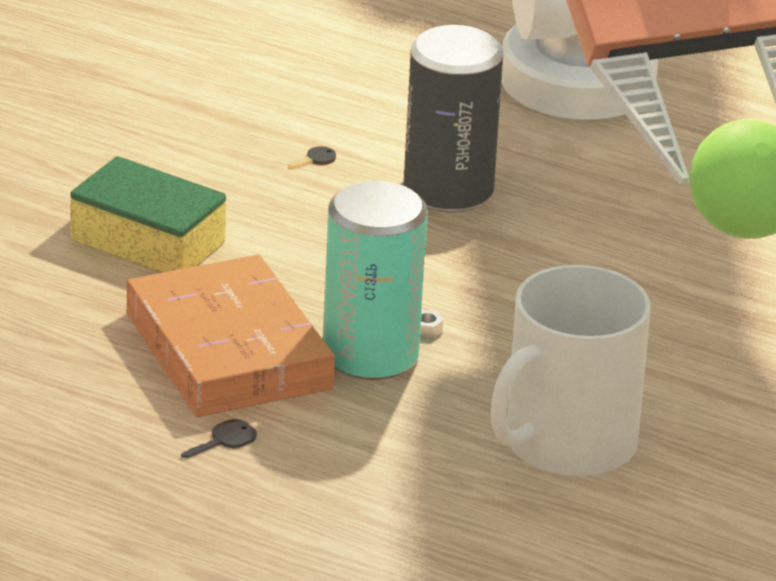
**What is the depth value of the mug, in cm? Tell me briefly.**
255 centimeters or so.

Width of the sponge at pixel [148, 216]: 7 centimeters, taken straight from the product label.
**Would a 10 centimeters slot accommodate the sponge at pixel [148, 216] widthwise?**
Yep

